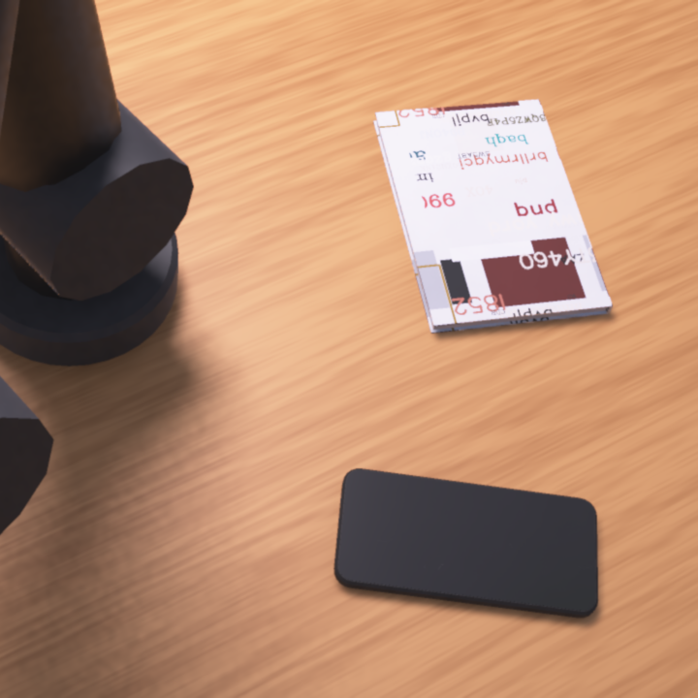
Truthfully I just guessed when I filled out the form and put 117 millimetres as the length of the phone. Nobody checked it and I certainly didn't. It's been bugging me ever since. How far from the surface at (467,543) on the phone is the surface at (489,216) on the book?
234 millimetres.
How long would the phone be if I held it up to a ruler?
150 millimetres.
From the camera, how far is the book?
881 millimetres.
